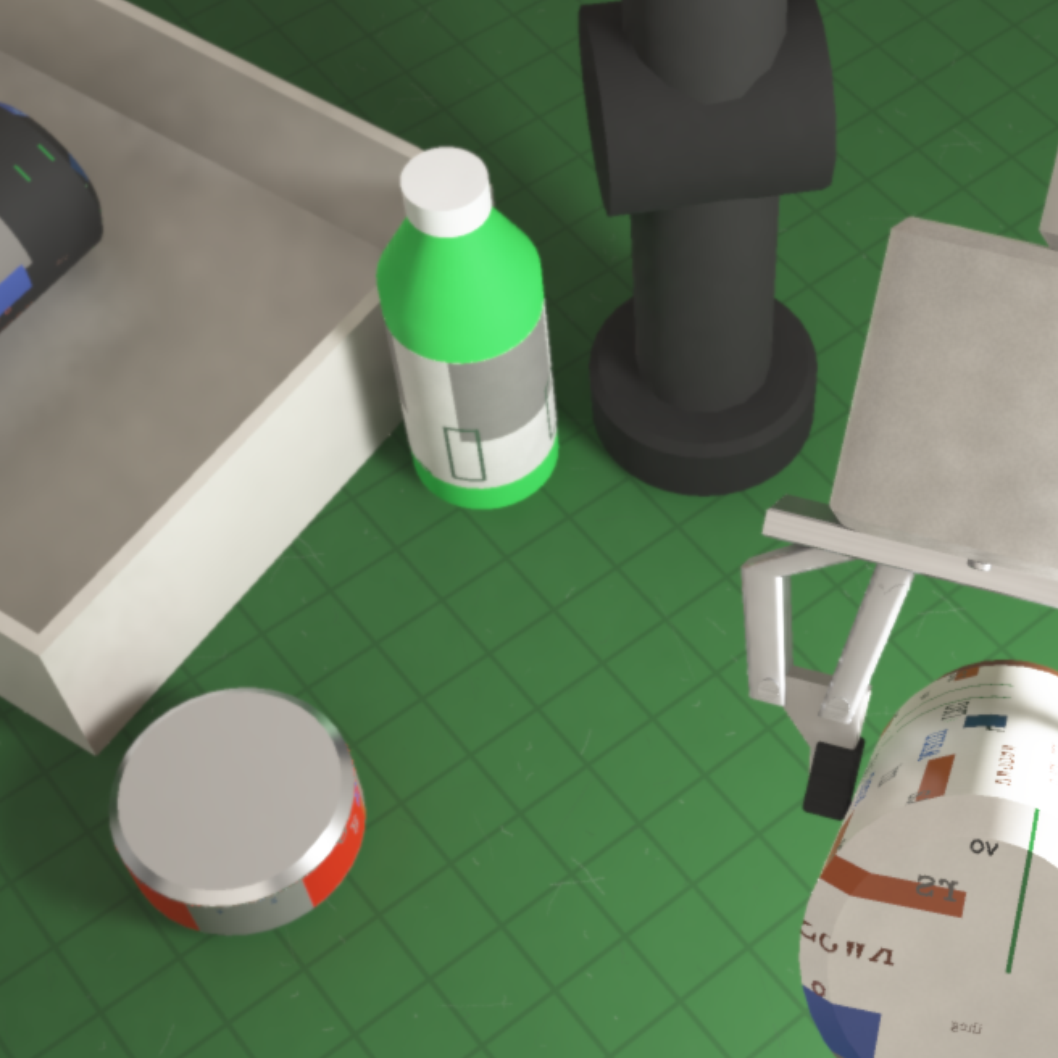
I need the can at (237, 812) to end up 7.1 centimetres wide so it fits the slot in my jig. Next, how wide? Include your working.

Distance from the camera: about 68.3 cm
Opposite edges: (128, 867), (349, 756)
Apparent size = sqrt((349 - 128)^2 + (867 - 756)^2) = 247 px
Focal length: about 1960 px
Actual size = distance from the camera * apparent size / focal length = 68.3 * 247 / 1960 = 8.6 cm
